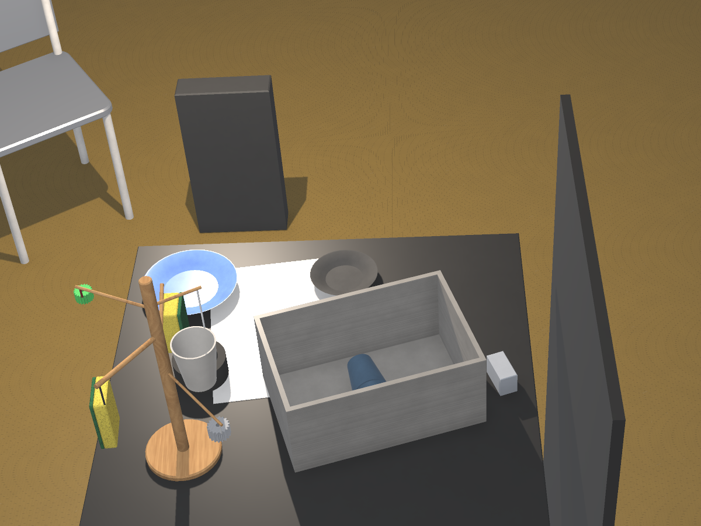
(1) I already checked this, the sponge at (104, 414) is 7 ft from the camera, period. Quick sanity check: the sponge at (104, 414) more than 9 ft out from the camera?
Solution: No
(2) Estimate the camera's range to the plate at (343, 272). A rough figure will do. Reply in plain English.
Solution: The z-distance from the camera to the plate at (343, 272) is 9 ft.
